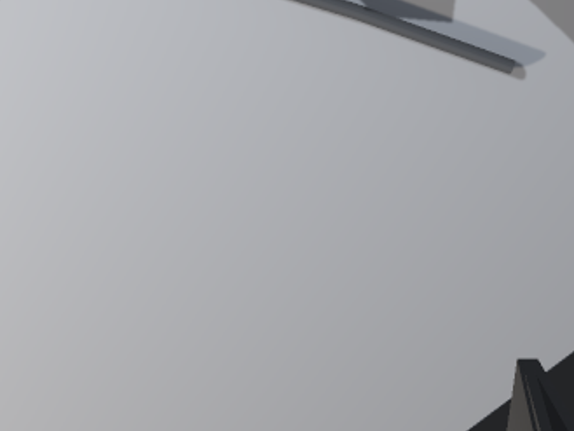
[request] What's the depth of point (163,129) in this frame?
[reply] 417 mm.
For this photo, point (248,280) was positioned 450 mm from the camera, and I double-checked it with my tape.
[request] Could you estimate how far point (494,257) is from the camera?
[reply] That's 424 mm.
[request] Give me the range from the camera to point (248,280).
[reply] 450 mm.
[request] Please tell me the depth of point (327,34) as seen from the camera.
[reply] The depth is 381 mm.
